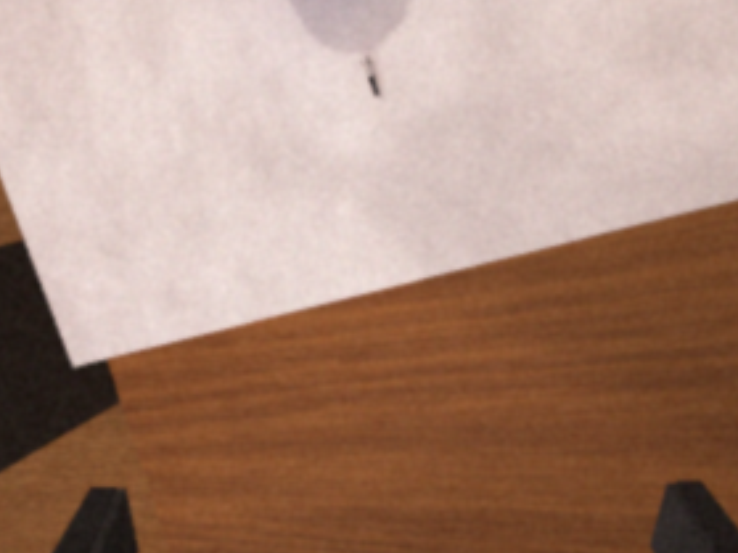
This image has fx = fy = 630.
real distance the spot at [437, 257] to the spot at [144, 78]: 240 millimeters
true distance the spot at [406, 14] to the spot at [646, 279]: 185 millimeters
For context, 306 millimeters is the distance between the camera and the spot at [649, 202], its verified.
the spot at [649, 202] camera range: 306 millimeters
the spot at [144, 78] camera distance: 423 millimeters
